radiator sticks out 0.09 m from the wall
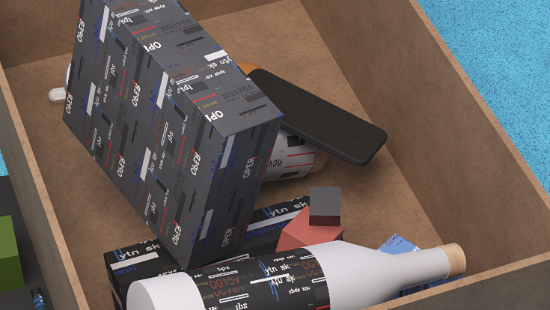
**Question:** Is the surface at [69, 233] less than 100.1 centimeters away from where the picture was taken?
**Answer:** No.

